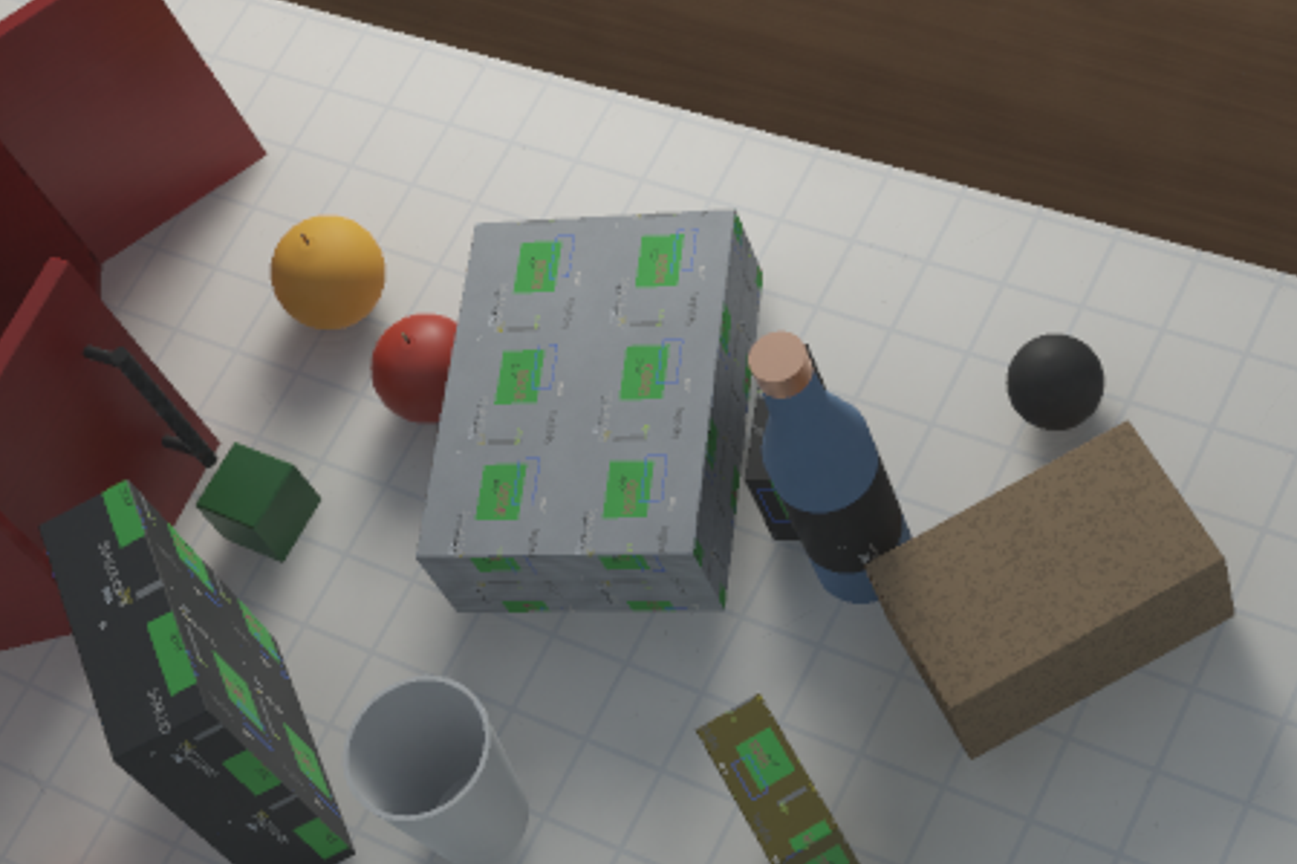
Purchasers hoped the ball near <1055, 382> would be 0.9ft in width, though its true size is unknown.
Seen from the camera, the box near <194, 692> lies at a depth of 4.4ft.
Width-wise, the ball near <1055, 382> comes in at 0.2ft.
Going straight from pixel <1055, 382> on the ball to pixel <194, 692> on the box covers 1.7ft.
